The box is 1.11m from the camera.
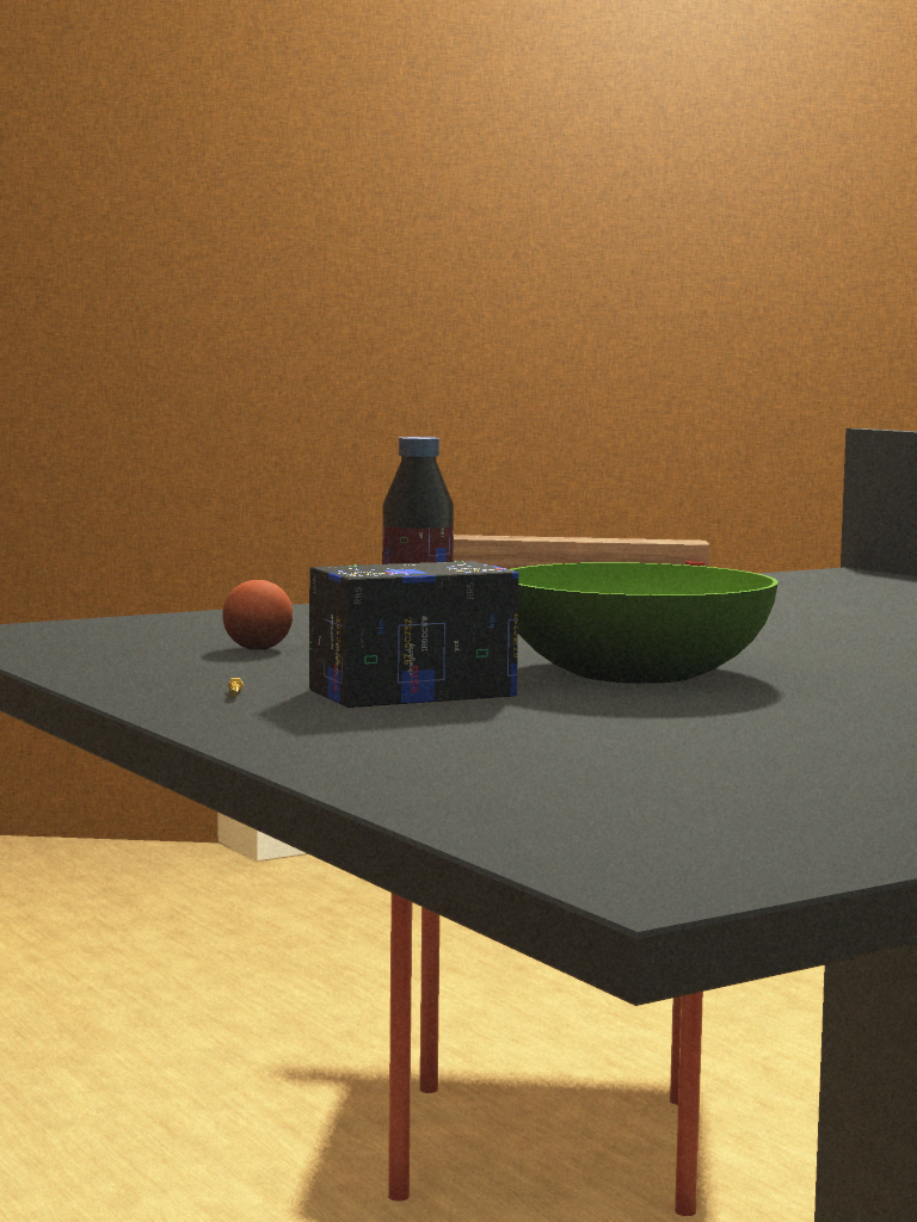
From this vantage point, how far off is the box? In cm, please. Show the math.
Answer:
Depth = 111.0 cm (as stated)
No estimate is needed, so the answer is 111.0 cm.
